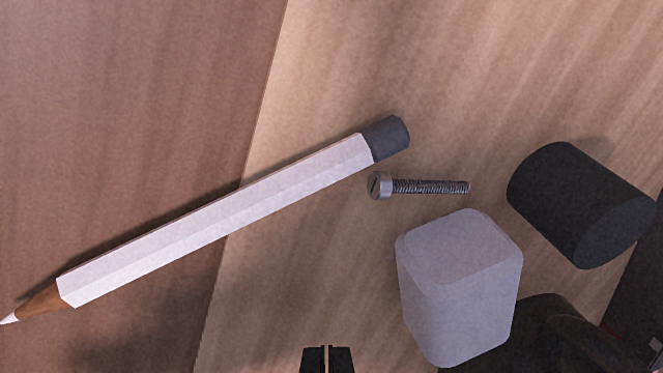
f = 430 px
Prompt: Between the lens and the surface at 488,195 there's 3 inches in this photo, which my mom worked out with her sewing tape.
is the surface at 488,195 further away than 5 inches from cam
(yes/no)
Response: no

